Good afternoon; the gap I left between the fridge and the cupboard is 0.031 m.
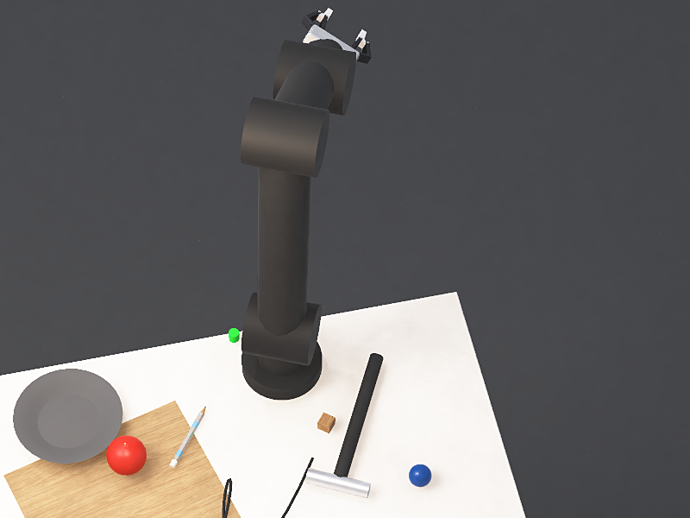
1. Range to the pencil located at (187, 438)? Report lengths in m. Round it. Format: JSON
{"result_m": 4}
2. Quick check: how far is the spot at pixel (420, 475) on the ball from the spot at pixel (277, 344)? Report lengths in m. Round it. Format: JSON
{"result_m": 0.3}
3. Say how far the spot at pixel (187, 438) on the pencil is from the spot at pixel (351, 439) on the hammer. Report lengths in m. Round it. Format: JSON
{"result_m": 0.3}
